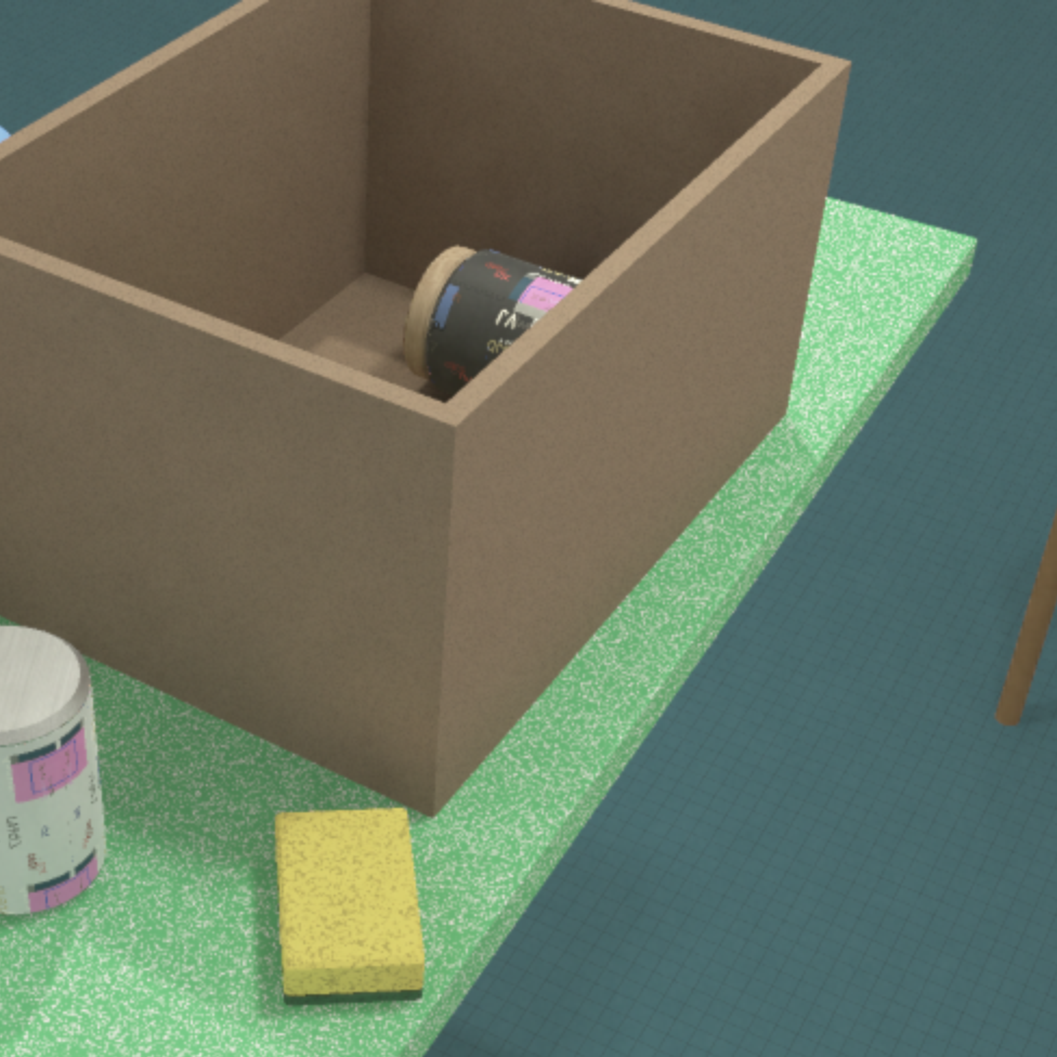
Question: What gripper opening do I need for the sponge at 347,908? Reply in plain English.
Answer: Probably around 5.8 cm.

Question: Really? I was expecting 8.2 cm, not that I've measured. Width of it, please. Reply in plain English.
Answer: Approximately 5.8 cm.

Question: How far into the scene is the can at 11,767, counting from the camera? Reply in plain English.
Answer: It's roughly 83.5 cm from the lens.

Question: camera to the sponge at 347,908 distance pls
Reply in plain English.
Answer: The sponge at 347,908 sits about 87 cm away.

